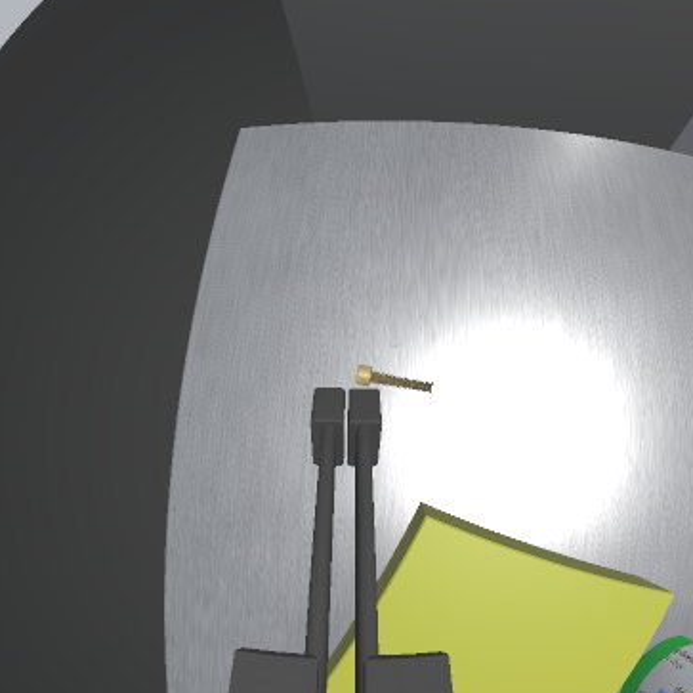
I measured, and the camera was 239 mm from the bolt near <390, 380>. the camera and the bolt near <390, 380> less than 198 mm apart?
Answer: nope
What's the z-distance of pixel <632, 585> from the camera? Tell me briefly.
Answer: 157 mm.
